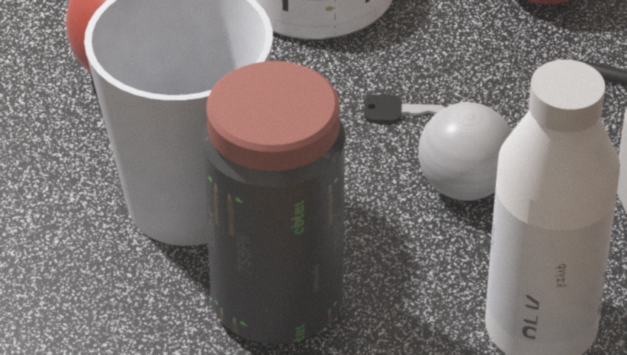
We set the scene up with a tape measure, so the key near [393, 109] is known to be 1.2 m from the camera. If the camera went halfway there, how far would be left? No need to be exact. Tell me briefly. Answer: That would be 0.6 m.
